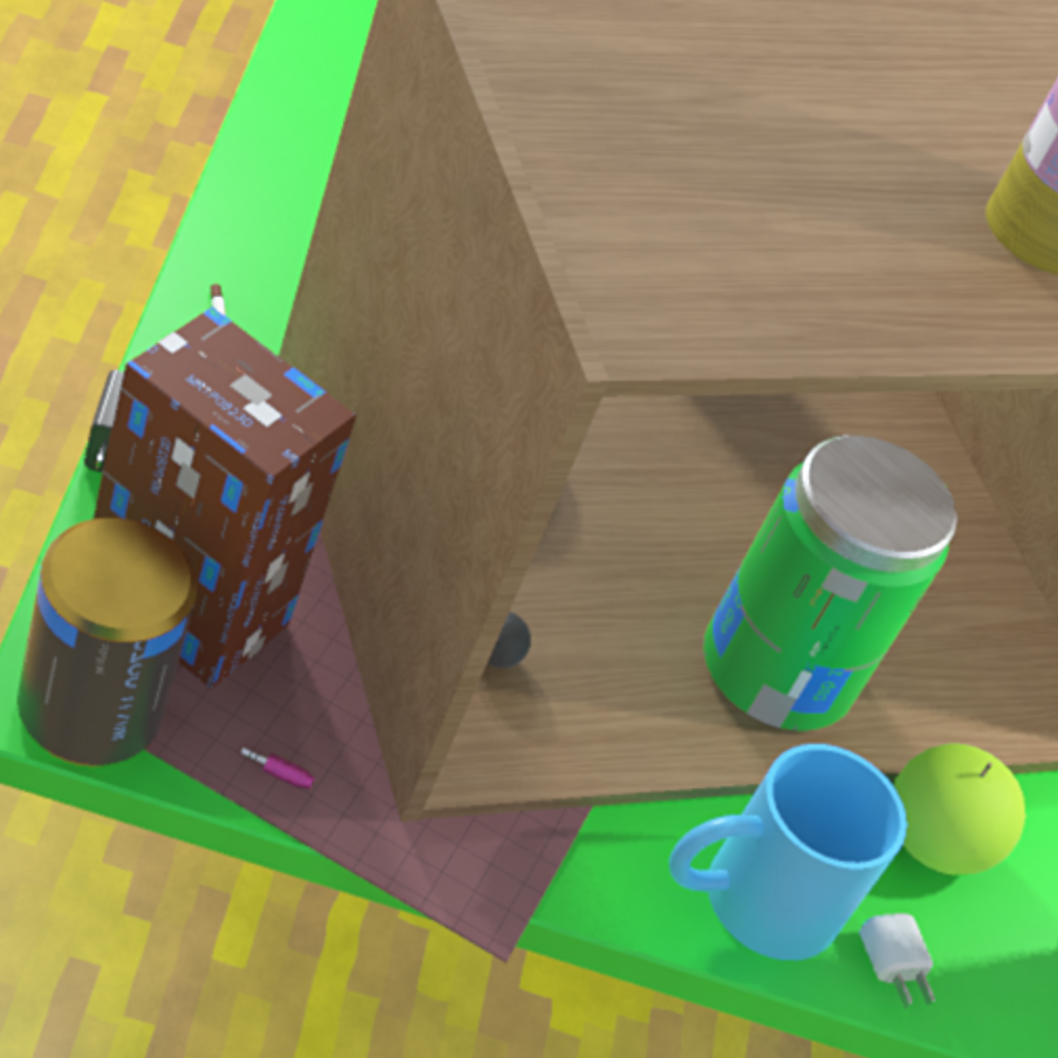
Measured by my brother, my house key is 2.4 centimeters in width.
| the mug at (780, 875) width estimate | 6.9 centimeters |
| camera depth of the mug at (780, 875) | 107.8 centimeters |
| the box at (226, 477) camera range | 106 centimeters |
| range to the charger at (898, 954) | 111.5 centimeters |
